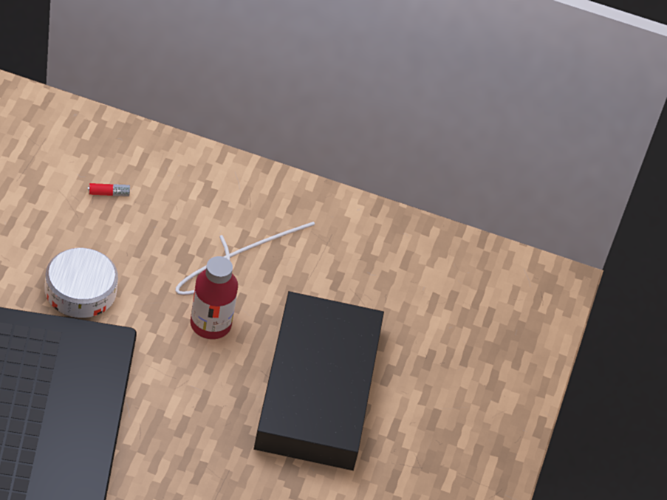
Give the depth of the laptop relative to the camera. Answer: Roughly 2.37 meters.
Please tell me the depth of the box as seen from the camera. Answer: Roughly 2.43 meters.
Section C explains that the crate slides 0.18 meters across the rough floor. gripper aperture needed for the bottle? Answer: Roughly 0.05 meters.
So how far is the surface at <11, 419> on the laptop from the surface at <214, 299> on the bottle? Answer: Roughly 0.27 meters.
